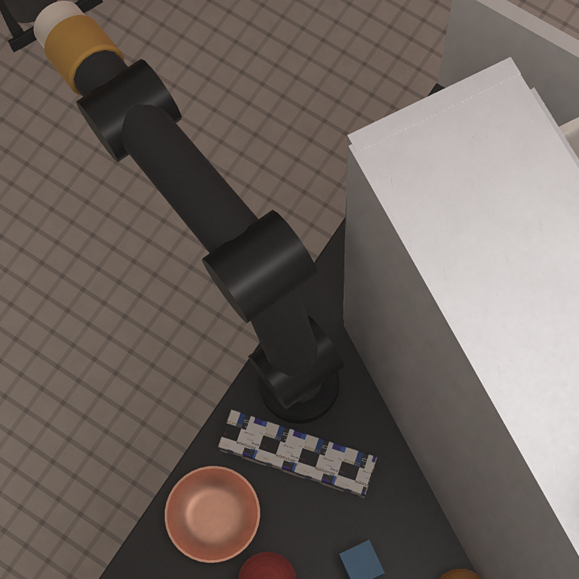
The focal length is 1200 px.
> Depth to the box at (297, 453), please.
4.9 feet.
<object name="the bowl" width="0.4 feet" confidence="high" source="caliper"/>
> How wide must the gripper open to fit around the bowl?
0.4 feet.
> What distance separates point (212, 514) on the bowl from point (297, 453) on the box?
0.5 feet.
